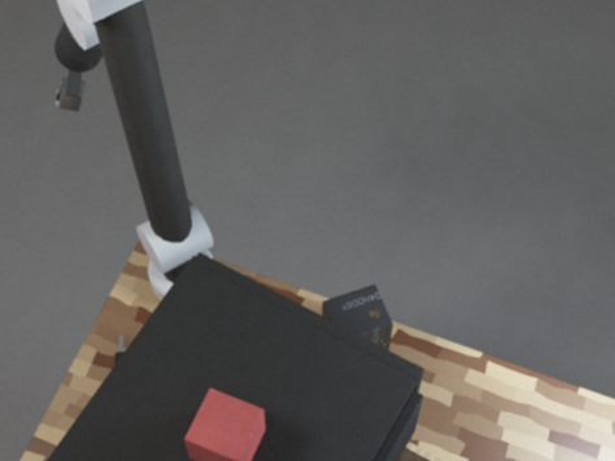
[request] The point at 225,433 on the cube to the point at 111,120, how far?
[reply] 1653 millimeters
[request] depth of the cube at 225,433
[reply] 1125 millimeters
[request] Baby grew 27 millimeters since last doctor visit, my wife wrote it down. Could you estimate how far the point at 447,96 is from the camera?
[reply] 2700 millimeters
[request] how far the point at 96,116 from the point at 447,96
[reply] 832 millimeters
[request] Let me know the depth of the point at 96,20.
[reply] 1090 millimeters
